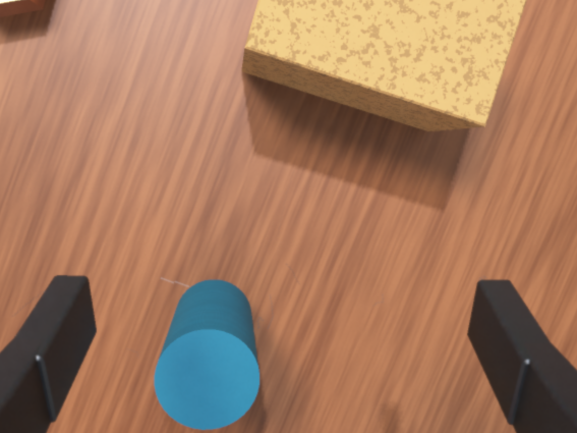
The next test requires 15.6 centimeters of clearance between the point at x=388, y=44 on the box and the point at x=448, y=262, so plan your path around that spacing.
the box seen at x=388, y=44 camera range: 21.4 centimeters
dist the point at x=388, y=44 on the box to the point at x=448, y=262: 12.6 centimeters
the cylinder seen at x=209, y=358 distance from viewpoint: 20.7 centimeters
